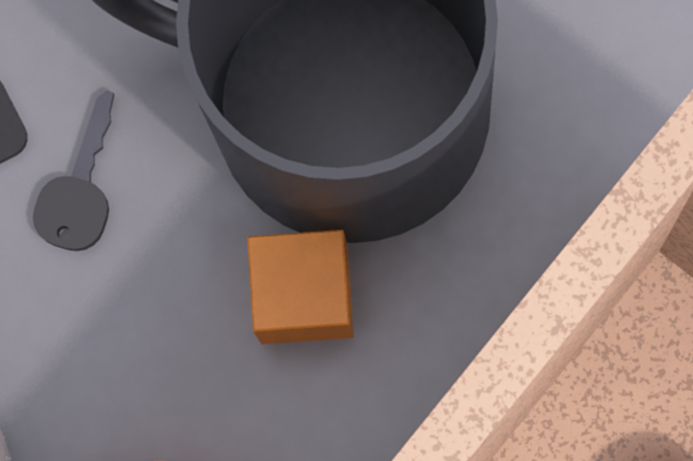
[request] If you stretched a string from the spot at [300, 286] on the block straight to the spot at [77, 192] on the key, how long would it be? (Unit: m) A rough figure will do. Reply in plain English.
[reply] Going straight from the spot at [300, 286] on the block to the spot at [77, 192] on the key covers 0.08 m.
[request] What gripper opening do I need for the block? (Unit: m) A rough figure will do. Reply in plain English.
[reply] The block has a width of 0.03 m.
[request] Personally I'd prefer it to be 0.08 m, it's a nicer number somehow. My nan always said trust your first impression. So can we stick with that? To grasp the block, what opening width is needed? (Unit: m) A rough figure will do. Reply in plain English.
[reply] In reality, the block is 0.03 m wide.
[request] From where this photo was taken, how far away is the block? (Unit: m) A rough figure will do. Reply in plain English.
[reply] Relative to the camera, the block sits at a depth of 0.58 m.
